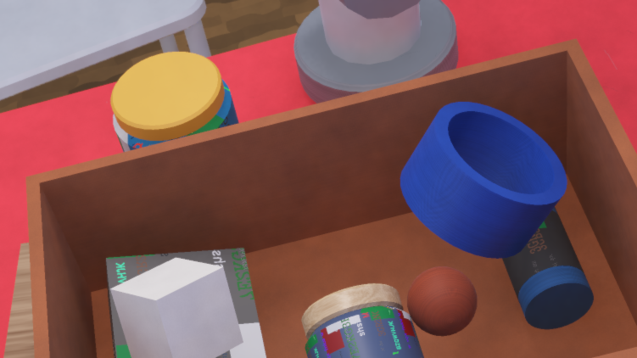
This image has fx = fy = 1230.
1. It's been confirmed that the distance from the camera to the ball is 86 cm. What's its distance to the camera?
86 cm
